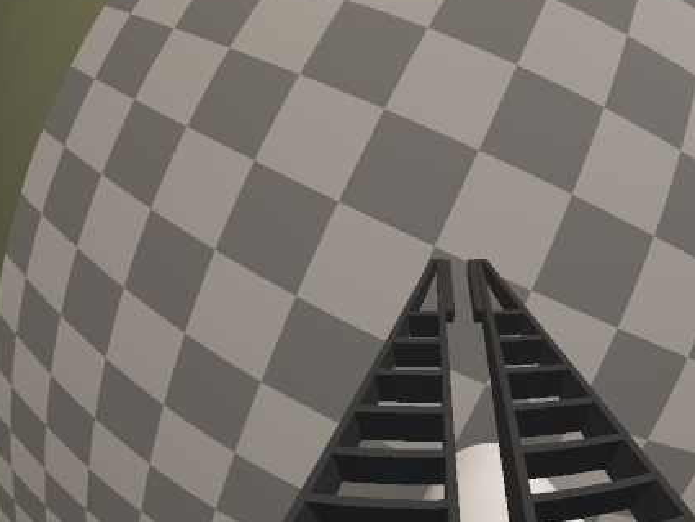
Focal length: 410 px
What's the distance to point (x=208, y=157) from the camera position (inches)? 8.1 inches.
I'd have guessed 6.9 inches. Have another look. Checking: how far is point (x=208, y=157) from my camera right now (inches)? 8.1 inches.
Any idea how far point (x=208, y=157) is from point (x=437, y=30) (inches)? 5.3 inches.
